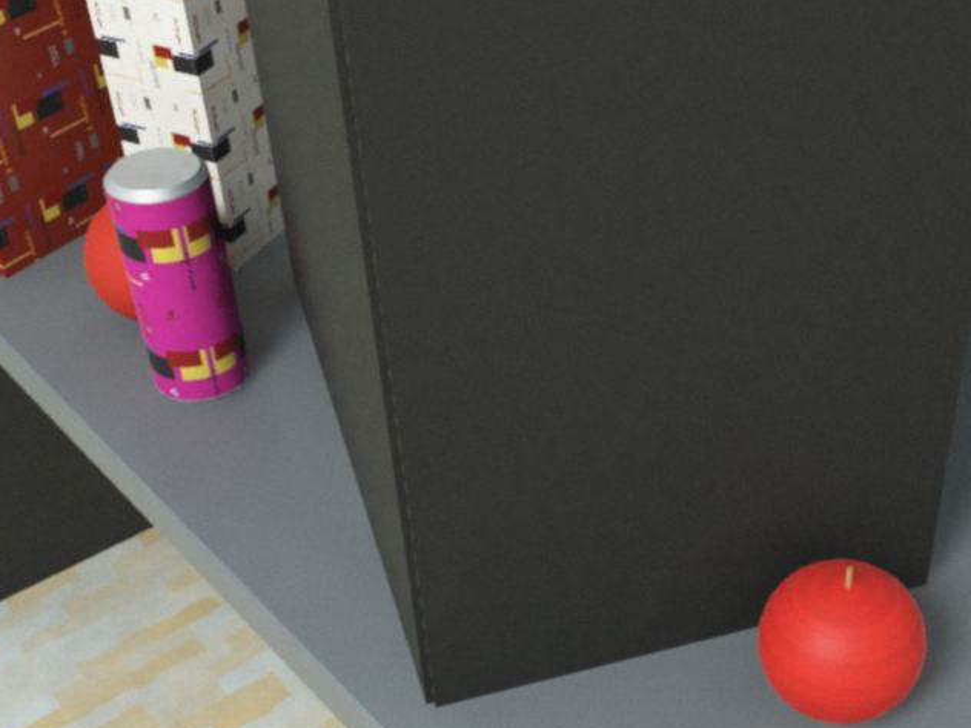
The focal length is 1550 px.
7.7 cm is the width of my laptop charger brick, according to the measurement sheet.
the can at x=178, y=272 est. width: 5.1 cm
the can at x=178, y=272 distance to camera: 80.9 cm
